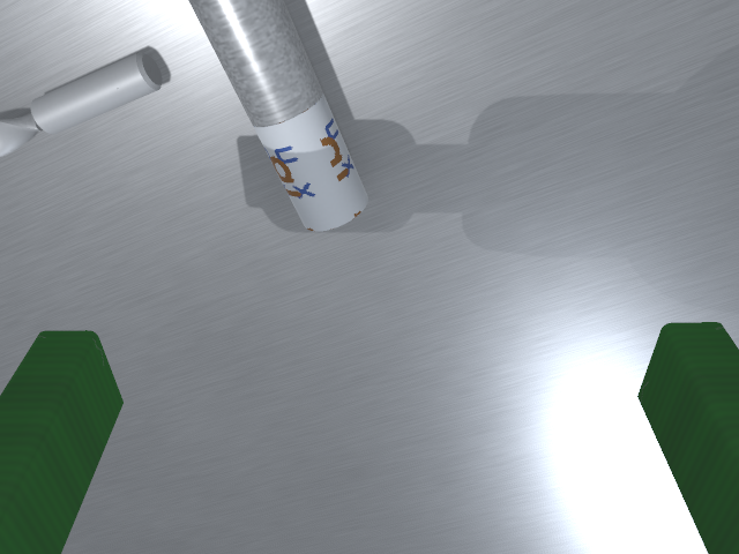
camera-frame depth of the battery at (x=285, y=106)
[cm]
13.7
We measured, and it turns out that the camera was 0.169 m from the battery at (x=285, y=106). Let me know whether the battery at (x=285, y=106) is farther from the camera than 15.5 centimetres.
yes
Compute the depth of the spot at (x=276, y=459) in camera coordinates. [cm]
29.4
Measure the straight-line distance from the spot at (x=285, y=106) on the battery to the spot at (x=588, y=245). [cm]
11.6
